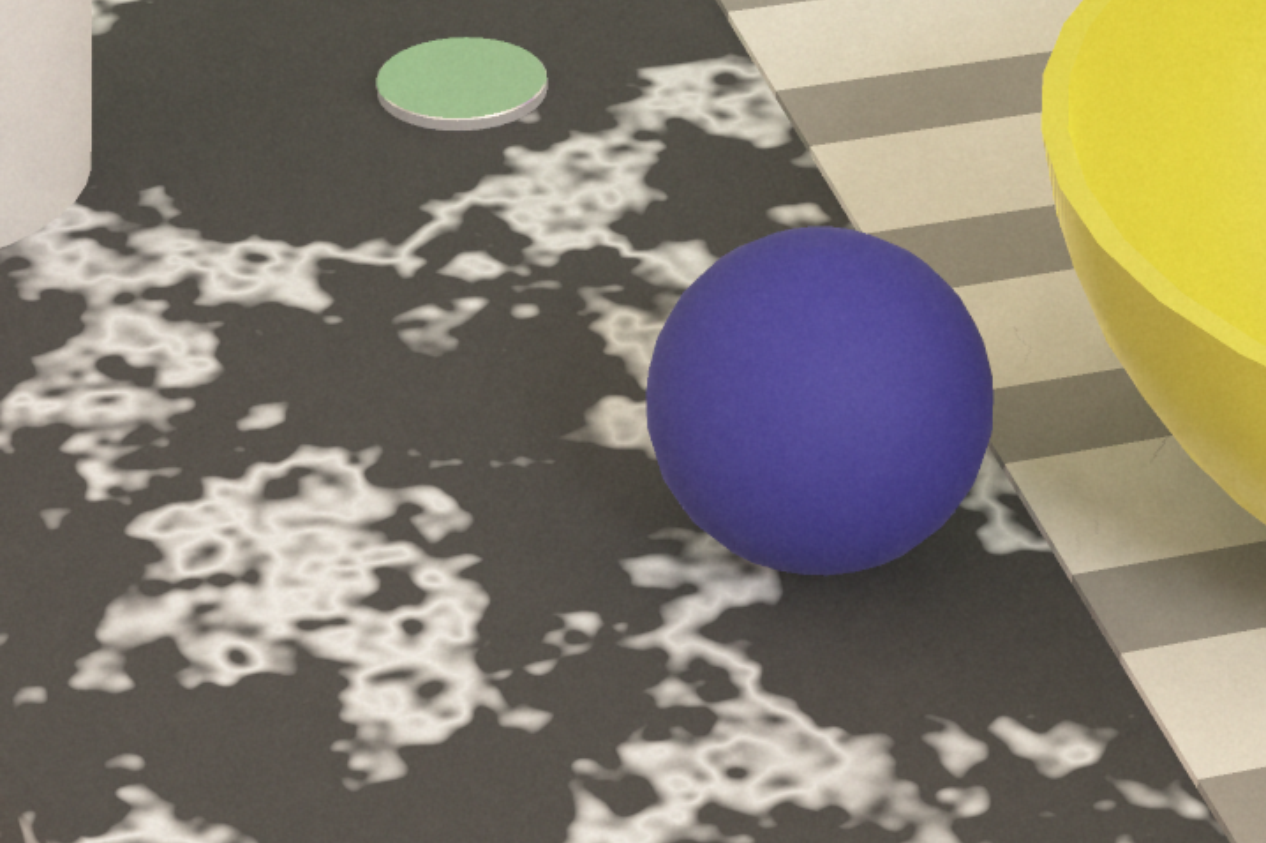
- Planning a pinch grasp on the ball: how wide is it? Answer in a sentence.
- For the ball, the width is 1.5 inches.
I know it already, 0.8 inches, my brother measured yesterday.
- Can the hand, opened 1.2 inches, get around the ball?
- Yes
